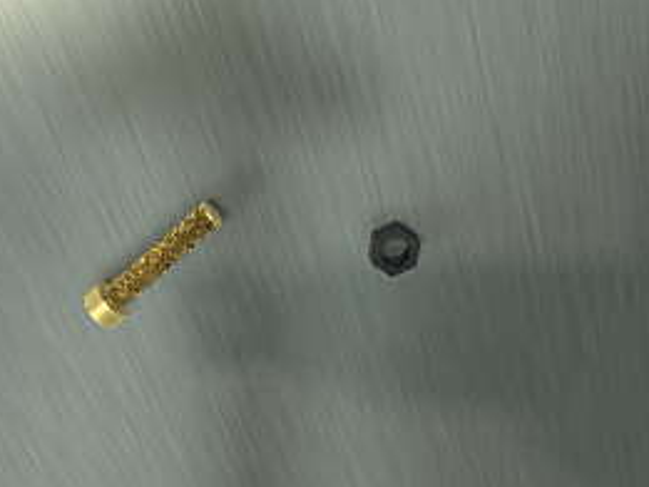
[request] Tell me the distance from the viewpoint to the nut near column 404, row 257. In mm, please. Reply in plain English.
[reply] The scene depth at the nut near column 404, row 257 is 247 mm.
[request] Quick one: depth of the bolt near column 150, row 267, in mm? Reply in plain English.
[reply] The distance between the lens and the bolt near column 150, row 267 is 232 mm.
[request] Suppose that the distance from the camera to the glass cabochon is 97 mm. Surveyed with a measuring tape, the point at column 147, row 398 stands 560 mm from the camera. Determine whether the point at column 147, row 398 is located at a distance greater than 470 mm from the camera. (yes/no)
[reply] yes
